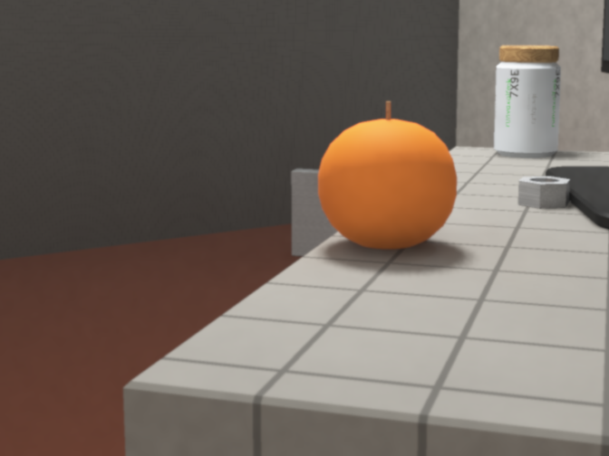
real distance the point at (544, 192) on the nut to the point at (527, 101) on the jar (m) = 0.259
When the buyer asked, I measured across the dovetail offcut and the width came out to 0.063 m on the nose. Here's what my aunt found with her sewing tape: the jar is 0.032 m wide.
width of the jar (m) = 0.032
